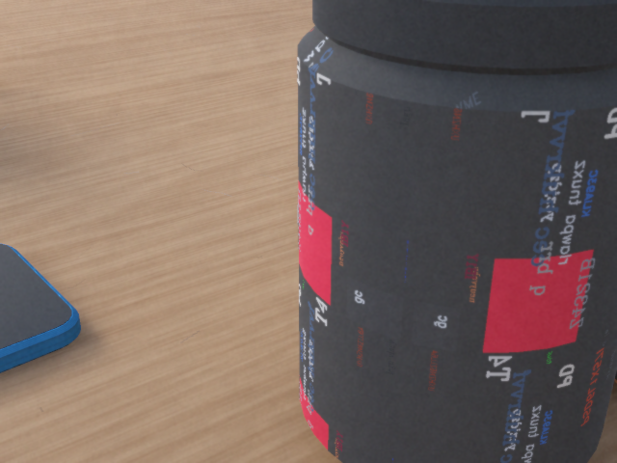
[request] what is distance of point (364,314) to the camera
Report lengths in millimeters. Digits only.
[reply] 176
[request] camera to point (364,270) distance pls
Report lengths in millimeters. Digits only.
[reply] 171
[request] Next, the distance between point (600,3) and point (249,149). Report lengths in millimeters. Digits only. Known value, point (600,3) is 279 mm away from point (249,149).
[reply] 279
